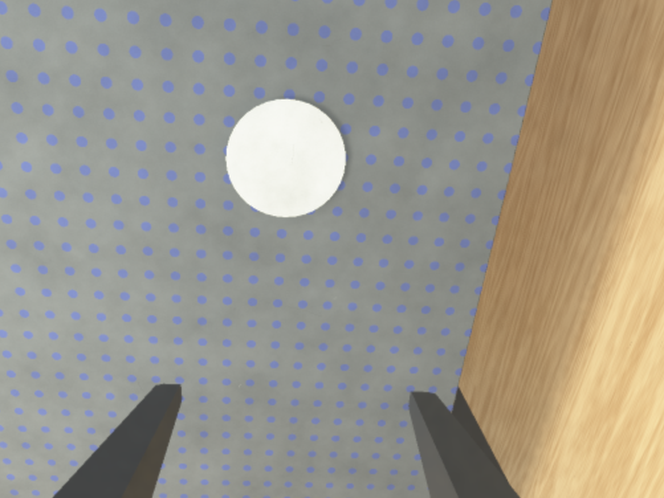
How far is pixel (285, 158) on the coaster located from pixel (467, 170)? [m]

0.157 m

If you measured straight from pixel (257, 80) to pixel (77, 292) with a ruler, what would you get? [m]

0.257 m

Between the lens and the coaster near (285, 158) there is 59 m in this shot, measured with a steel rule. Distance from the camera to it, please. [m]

About 0.352 m, going by the photo. Is 59 m a typo?

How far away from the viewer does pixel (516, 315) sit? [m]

0.956 m

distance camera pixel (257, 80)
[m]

0.328 m

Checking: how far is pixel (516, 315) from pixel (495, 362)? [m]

0.146 m

